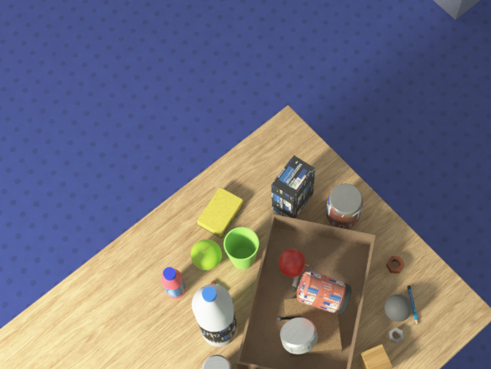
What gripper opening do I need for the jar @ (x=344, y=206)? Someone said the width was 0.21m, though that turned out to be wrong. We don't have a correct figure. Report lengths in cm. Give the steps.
Distance from the camera ≈ 202.6 cm
Opposite edges: (327, 202), (361, 209)
Size in the image = √((361 - 327)² + (209 - 202)²) = 35 px
Focal length ≈ 830 px
True size = distance from the camera · size in the image / focal length = 202.6 · 35 / 830 = 8.5 cm
